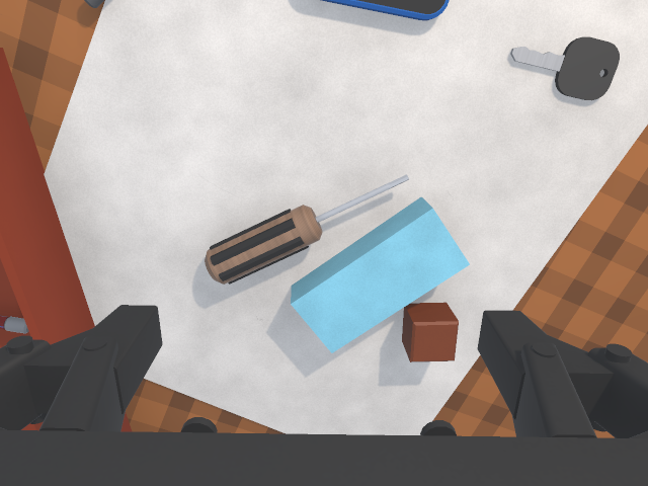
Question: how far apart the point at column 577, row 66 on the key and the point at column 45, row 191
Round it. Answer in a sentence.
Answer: The segment joining the point at column 577, row 66 on the key and the point at column 45, row 191 has a length of 11 inches.

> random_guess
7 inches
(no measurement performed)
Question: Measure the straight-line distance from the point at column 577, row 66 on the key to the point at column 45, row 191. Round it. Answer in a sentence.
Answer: In the real scene, the point at column 577, row 66 on the key and the point at column 45, row 191 are separated by 11 inches, point to point.

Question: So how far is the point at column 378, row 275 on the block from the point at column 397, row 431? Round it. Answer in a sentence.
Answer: The 3D distance between the point at column 378, row 275 on the block and the point at column 397, row 431 comes to 5 inches.

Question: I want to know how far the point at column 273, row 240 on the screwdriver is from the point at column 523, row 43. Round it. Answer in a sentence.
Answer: Measured point to point, the point at column 273, row 240 on the screwdriver and the point at column 523, row 43 are 6 inches apart.

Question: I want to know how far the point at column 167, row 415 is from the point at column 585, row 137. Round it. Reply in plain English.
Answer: Straight-line distance, the point at column 167, row 415 to the point at column 585, row 137: 11 inches.

